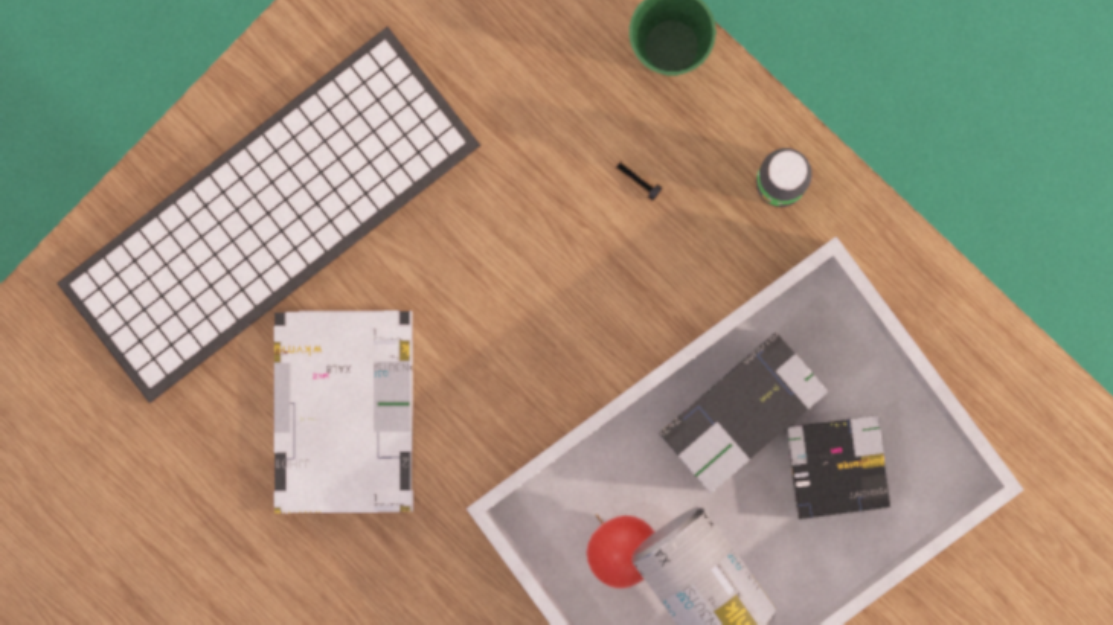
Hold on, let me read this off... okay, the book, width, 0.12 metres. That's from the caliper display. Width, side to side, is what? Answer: You said it's 0.12 metres.
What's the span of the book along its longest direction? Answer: 0.17 metres.
